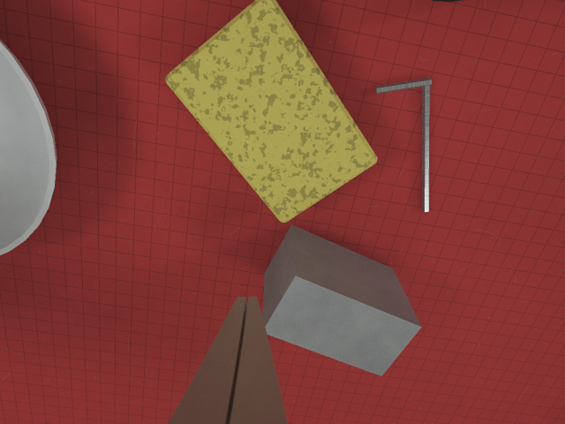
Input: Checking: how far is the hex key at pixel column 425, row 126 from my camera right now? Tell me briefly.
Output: It's roughly 0.23 metres from the lens.
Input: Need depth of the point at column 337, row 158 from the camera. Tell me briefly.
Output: 0.21 metres.
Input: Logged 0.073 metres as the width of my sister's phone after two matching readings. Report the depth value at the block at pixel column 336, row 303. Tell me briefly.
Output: That's 0.214 metres.
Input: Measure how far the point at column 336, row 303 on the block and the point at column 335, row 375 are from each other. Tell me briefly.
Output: ~0.136 metres
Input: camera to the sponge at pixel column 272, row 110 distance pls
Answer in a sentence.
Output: The camera is 0.199 metres from the sponge at pixel column 272, row 110.
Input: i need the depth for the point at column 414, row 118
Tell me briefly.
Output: Roughly 0.232 metres from the viewpoint.
